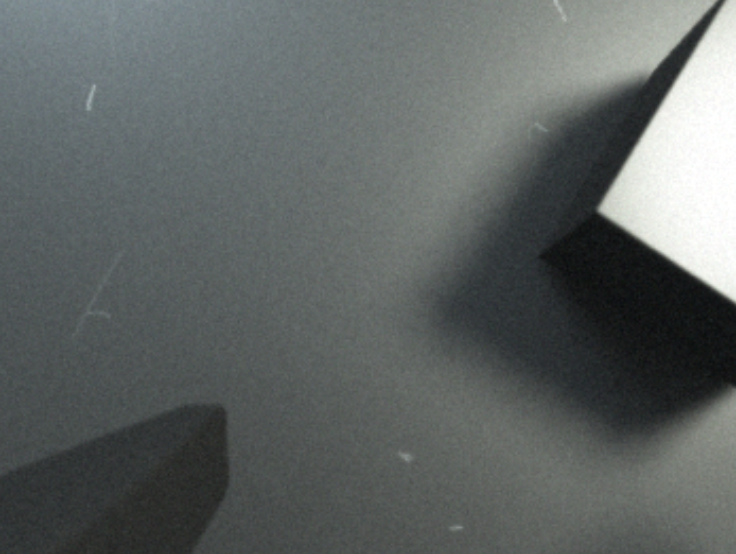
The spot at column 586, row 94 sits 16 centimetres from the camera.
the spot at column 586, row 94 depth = 16 centimetres.
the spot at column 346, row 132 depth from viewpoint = 16 centimetres.
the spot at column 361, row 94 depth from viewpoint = 16 centimetres.
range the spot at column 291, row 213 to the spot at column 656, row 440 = 7 centimetres.
